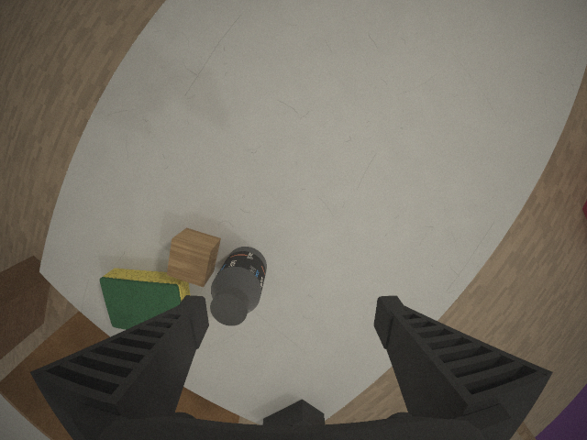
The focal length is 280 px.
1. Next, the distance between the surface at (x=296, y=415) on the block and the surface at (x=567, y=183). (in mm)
2029 millimetres
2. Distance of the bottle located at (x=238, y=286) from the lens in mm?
221 millimetres
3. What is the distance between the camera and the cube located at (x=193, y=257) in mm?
256 millimetres
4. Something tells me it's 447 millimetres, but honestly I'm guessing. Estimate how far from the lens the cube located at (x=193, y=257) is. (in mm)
256 millimetres
